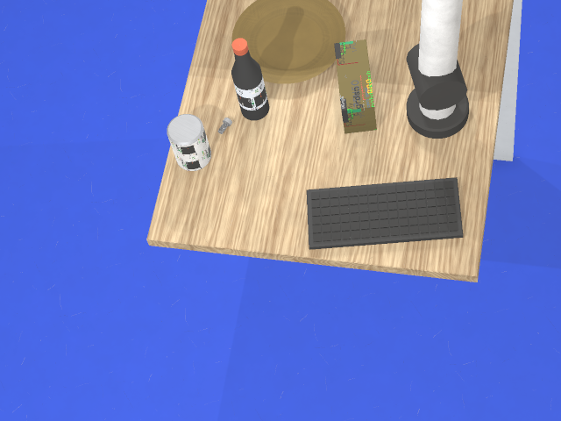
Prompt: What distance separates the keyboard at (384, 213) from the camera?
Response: 2.73 m

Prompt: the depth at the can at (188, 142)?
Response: 2.75 m

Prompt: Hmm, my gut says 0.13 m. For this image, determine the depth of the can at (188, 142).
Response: 2.75 m

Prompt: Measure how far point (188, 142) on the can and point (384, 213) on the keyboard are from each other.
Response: 0.41 m

